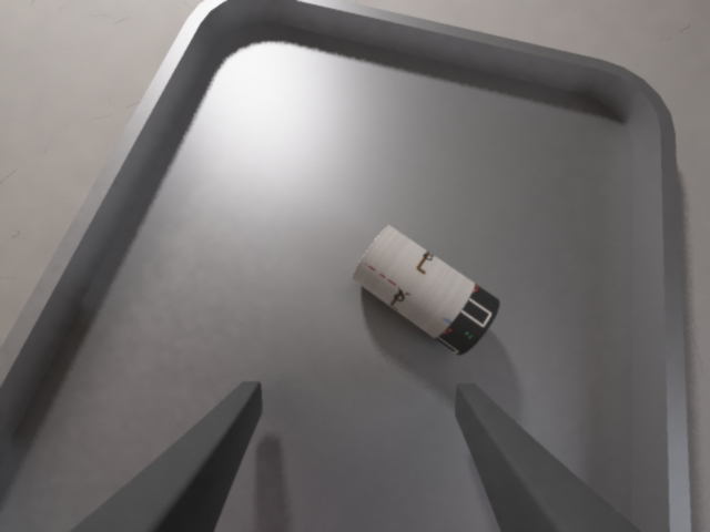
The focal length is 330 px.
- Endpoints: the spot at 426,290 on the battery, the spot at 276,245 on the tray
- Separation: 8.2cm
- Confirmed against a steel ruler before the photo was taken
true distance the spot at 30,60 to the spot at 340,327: 25.6cm
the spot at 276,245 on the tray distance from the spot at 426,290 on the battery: 8.2cm
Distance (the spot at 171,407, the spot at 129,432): 2cm
